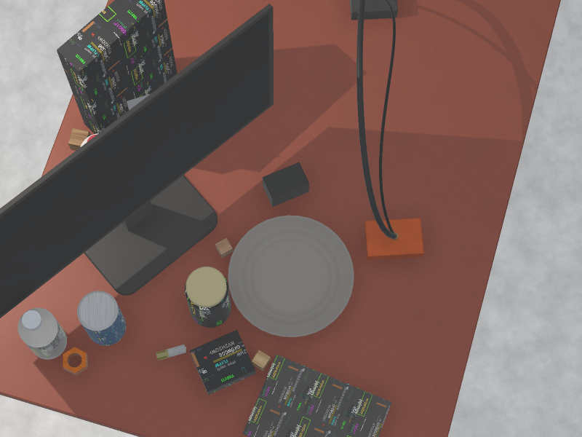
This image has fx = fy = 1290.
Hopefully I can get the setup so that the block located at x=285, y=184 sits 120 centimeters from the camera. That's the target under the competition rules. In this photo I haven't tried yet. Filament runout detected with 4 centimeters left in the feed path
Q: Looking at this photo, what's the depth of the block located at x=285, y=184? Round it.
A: 222 centimeters
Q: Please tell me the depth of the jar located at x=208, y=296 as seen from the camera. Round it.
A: 205 centimeters
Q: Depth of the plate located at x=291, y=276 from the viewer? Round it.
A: 221 centimeters
